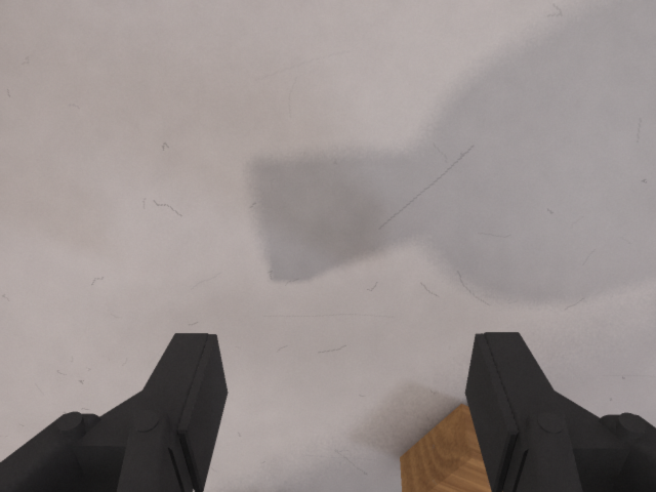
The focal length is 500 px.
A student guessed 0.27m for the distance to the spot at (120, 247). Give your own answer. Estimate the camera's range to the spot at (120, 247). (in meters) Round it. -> 0.15m
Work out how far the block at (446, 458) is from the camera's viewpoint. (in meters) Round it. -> 0.17m
